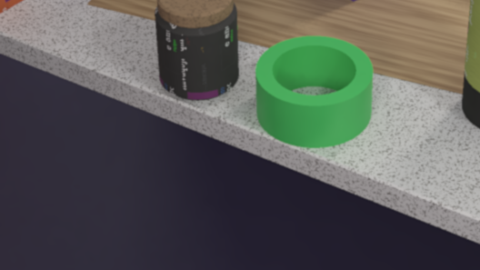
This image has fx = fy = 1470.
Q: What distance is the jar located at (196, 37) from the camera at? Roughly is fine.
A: I'd say 1.3 m.
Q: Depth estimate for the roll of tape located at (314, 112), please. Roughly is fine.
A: Estimated at 1.3 m.
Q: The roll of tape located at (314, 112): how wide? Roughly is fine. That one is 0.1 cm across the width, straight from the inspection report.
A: Roughly 0.1 m. The 0.1 cm figure must have the wrong number or unit.
